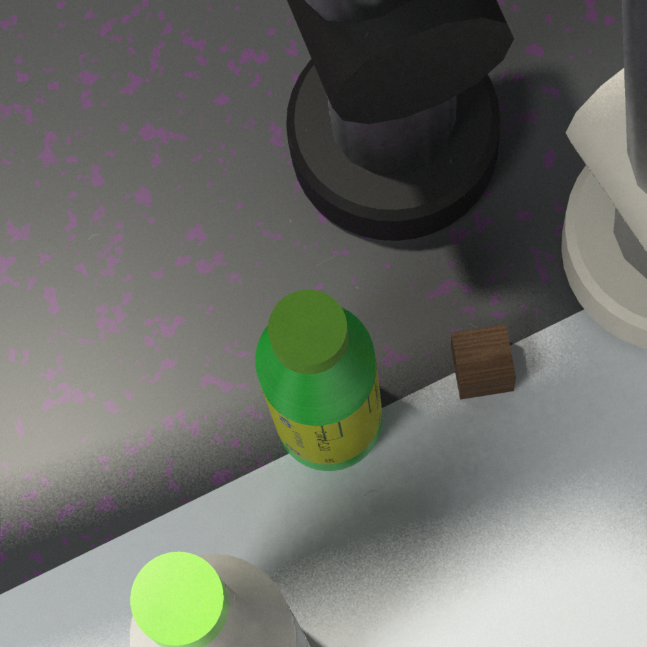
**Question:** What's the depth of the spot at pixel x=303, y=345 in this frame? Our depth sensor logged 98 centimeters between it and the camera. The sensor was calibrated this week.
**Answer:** 98 centimeters

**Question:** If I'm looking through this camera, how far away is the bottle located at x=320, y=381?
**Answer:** 100.6 centimeters

